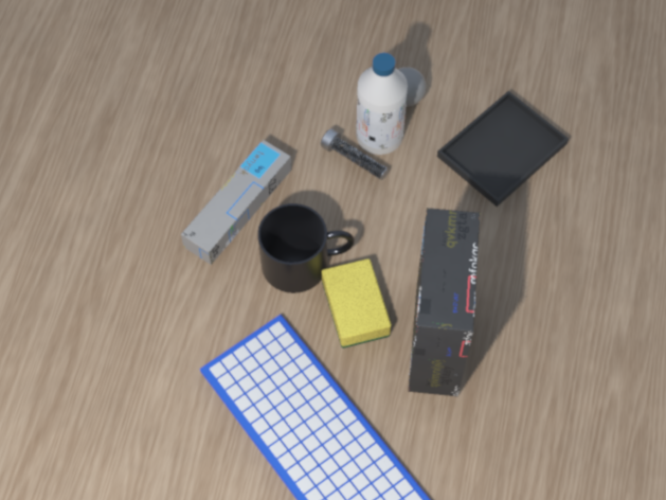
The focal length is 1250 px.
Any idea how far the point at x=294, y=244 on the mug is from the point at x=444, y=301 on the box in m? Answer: 0.33 m.
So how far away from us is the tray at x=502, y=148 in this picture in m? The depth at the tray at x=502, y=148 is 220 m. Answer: Roughly 1.79 m. The 220 m figure must have the wrong number or unit.
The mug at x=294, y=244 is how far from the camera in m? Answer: 1.71 m.
